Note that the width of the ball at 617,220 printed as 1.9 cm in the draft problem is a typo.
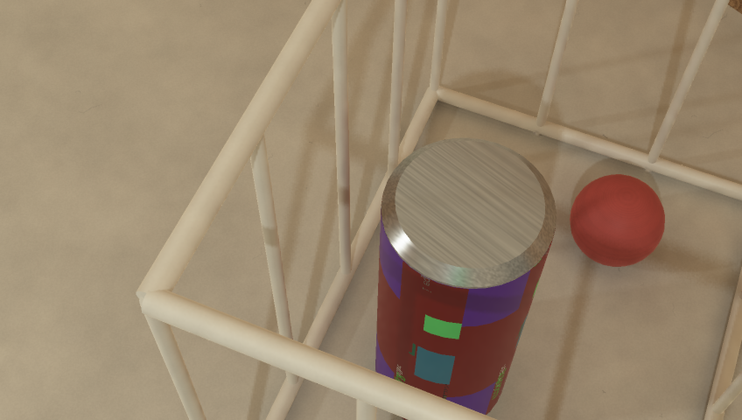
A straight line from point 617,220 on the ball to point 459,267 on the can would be 14.5 cm long.
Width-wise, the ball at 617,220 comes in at 3.9 cm.
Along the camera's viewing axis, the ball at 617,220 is 40.7 cm out.
